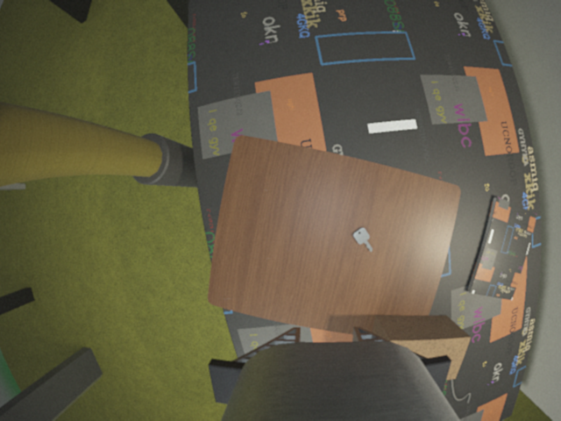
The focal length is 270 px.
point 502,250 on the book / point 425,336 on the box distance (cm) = 23.1
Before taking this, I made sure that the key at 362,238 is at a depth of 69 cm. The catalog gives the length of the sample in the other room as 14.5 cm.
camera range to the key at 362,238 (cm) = 69
